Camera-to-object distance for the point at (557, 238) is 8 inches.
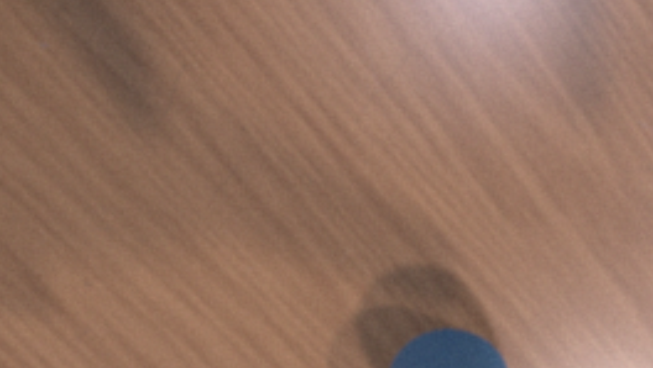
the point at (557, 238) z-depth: 8 inches
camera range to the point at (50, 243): 9.1 inches
